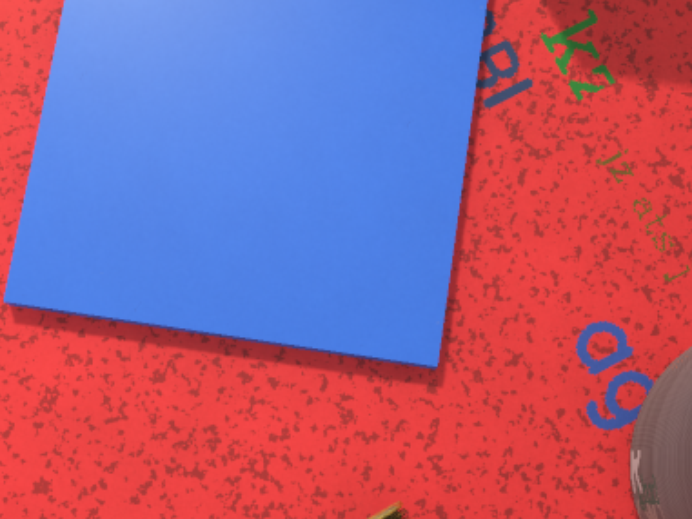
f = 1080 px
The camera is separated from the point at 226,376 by 24.4 cm.
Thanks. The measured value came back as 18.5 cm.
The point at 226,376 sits 18.5 cm from the camera.
